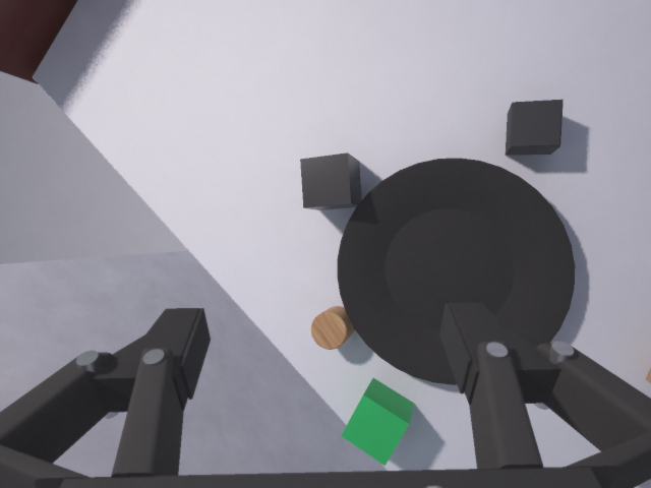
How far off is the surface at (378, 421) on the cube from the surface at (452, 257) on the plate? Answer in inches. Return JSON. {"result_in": 5.8}
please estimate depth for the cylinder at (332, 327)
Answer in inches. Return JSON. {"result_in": 13.9}
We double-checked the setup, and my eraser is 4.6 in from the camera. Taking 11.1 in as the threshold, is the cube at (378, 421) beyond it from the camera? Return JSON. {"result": true}
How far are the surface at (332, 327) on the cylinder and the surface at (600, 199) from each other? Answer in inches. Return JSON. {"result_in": 9.3}
